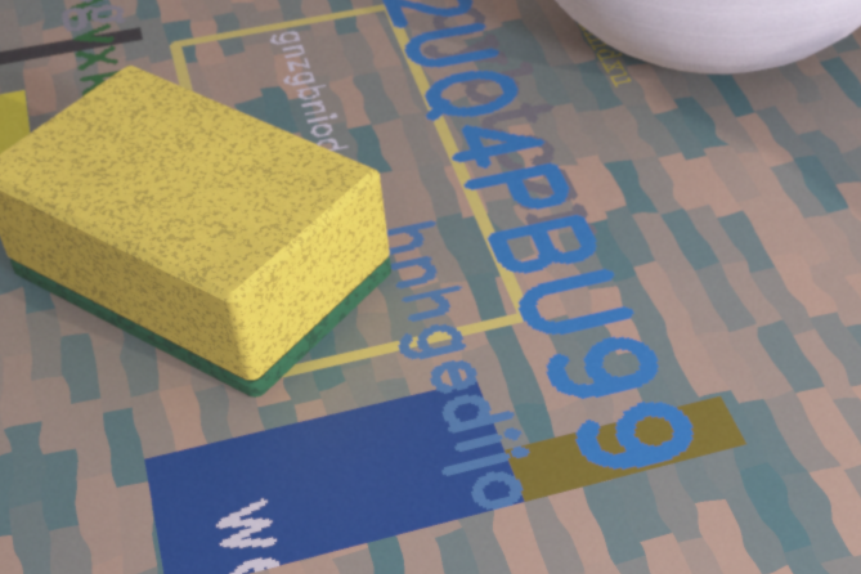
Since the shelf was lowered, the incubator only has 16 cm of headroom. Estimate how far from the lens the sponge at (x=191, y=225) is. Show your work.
Actual size ≈ 10.3 cm
Opposite edges: (28, 135), (356, 305)
Size in pixels = √((356 − 28)² + (305 − 135)²) = 369 px
Focal length ≈ 1400 px
Depth = focal length × actual size / size in pixels = 1400 × 10.3 / 369 = 39.1 cm
